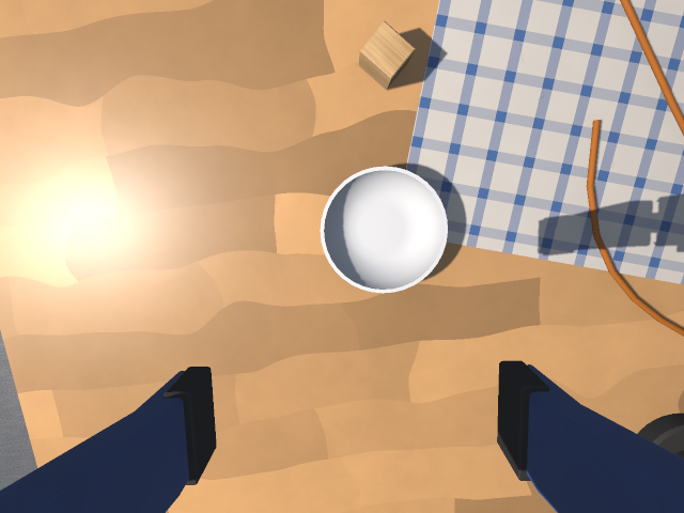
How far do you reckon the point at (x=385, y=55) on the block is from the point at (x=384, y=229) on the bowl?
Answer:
5.4 inches.
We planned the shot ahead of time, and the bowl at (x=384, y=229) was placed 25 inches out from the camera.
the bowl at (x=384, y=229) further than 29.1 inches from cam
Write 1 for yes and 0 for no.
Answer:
0
